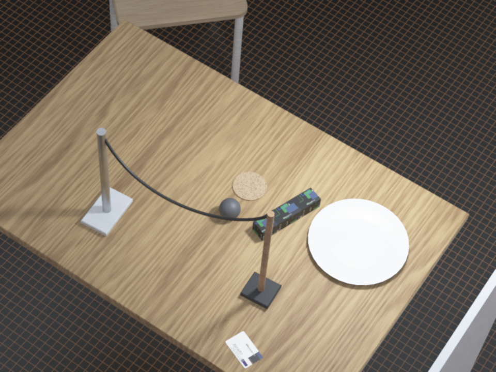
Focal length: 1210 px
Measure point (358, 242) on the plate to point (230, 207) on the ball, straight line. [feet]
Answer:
1.1 feet
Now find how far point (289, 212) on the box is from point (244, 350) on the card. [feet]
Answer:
1.3 feet
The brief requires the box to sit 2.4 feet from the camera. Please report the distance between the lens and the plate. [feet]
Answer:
10.2 feet
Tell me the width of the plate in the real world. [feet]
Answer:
0.8 feet
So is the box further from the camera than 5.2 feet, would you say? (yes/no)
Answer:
yes
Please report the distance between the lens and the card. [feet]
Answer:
9.6 feet
